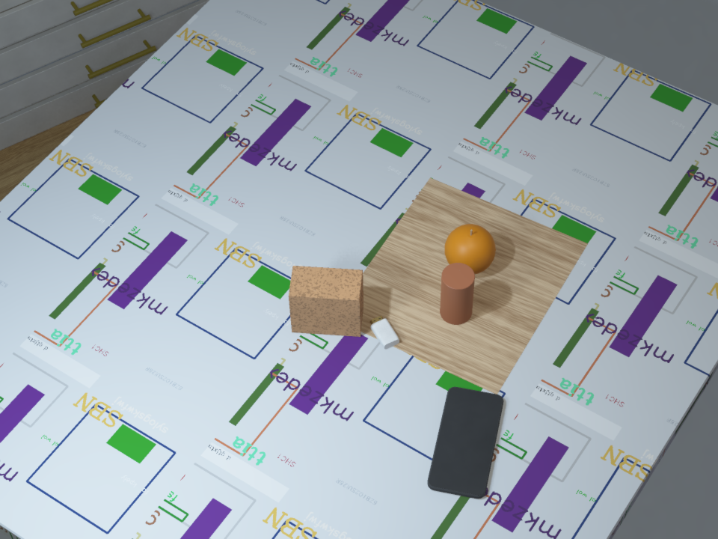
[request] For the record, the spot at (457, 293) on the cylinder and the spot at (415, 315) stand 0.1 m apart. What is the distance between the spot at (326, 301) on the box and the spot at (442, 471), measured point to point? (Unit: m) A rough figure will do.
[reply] about 0.3 m
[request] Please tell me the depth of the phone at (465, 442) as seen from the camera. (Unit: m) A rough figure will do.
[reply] about 2.1 m
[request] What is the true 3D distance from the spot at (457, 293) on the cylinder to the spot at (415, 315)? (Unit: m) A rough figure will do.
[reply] 0.1 m
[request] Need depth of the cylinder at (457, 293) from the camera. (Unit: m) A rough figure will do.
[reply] about 2.1 m
